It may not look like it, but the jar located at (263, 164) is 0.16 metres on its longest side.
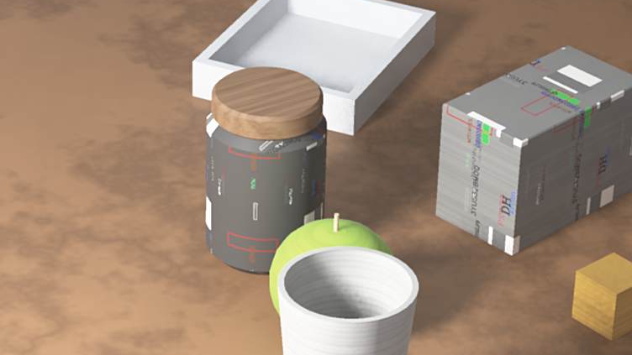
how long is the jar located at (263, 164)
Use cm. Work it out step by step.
Actual size = 16.0 cm (from the question)
So the length is 16.0 cm.
